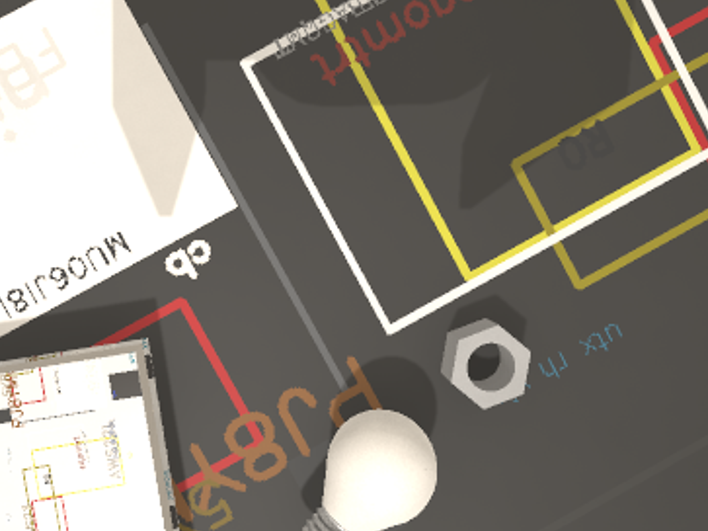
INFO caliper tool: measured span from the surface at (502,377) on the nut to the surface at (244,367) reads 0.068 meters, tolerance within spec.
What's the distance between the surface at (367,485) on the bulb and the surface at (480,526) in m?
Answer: approx. 0.05 meters
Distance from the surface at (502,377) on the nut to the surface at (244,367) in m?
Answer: 0.068 meters
